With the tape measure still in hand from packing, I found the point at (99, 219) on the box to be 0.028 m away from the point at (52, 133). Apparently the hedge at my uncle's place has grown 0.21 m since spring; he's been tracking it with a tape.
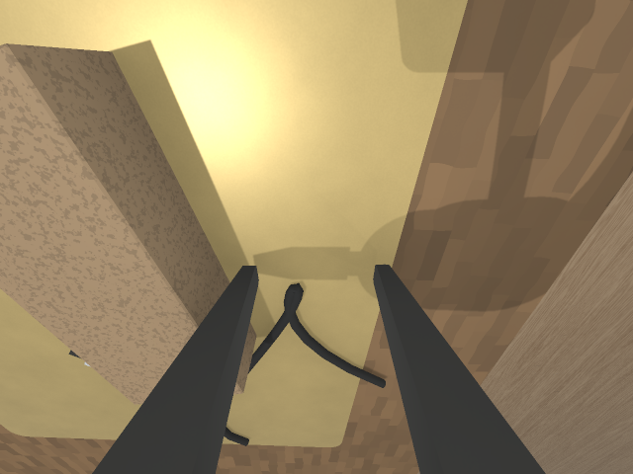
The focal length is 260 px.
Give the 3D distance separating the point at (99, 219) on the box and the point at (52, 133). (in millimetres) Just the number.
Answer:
28
